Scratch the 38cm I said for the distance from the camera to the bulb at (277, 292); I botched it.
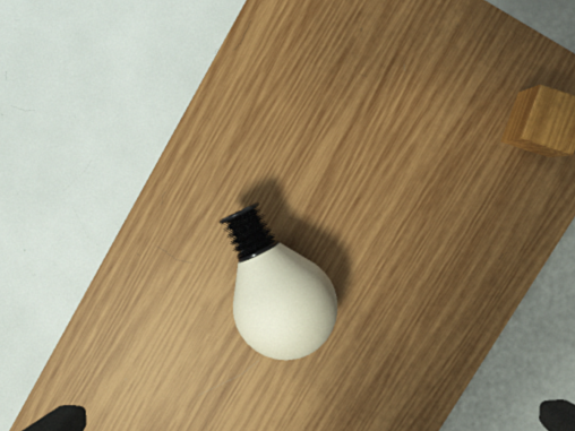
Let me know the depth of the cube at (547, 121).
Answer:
approximately 30.7cm
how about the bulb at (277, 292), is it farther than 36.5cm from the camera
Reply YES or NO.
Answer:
NO
